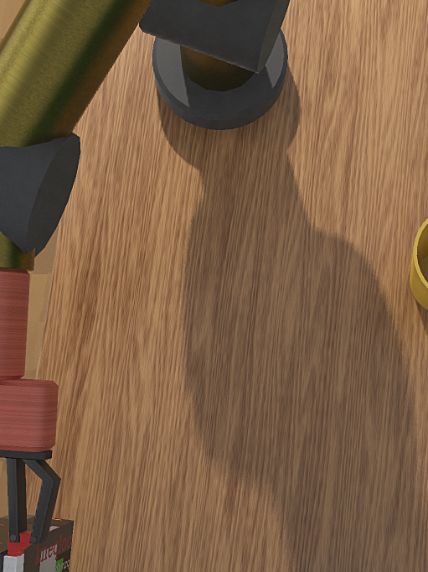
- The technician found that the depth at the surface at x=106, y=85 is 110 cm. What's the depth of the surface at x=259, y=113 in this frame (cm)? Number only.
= 107.6
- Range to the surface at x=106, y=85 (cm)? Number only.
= 110
